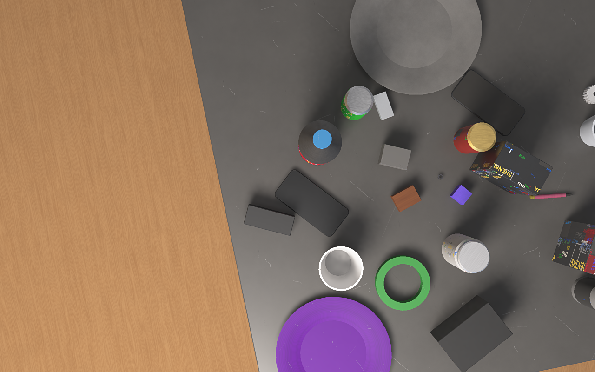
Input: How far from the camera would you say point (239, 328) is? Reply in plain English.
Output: The camera sees point (239, 328) at a depth of 2.4 m.
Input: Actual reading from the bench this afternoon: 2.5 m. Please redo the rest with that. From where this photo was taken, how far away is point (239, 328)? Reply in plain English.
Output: The distance from the camera to point (239, 328) is 2.5 m.
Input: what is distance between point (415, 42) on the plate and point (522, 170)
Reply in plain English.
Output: From point (415, 42) on the plate to point (522, 170) it is 0.36 m.
